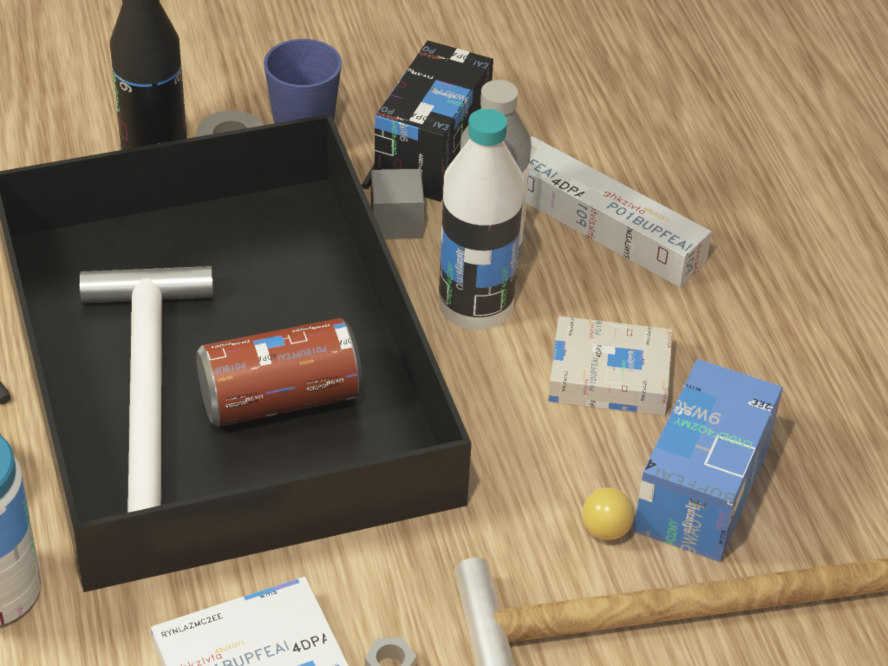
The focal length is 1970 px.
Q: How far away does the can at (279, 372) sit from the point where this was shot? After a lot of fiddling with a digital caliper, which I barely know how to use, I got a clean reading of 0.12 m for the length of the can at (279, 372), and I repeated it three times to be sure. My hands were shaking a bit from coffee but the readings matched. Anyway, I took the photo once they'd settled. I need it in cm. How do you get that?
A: True size = 12.0 cm (your figure)
Edge pixels: (200, 388), (359, 356)
Apparent size = sqrt((359 - 200)^2 + (388 - 356)^2) = 162 px
Distance from the camera = focal length * true size / apparent size = 1970 * 12.0 / 162 = 145.9 cm
